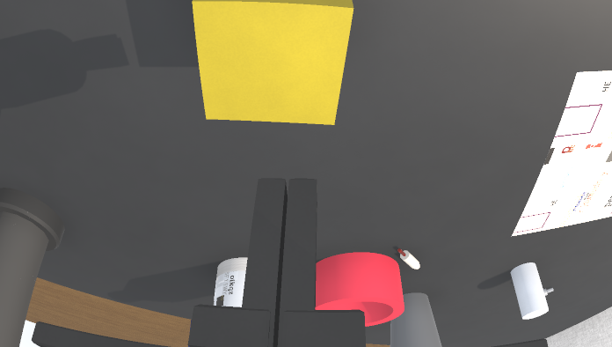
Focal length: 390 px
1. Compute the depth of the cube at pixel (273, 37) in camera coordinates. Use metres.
0.134 m
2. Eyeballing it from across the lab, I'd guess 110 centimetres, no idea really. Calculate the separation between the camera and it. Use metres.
0.134 m
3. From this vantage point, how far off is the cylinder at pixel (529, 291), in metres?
0.396 m
